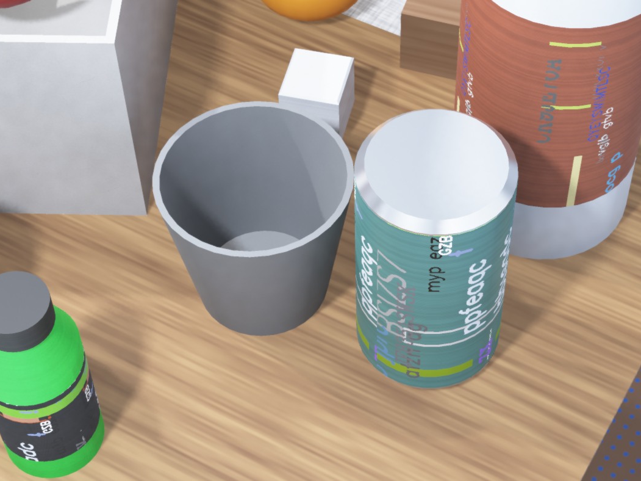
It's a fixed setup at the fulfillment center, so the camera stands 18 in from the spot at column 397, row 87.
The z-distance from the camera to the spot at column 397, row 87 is 18 in.
